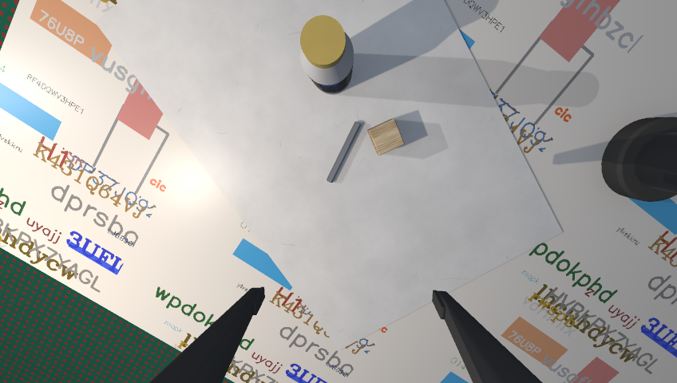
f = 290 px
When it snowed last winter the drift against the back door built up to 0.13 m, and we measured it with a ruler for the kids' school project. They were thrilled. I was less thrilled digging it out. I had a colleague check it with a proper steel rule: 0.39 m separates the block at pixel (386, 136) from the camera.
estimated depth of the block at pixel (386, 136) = 0.39 m
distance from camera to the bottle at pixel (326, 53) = 0.25 m
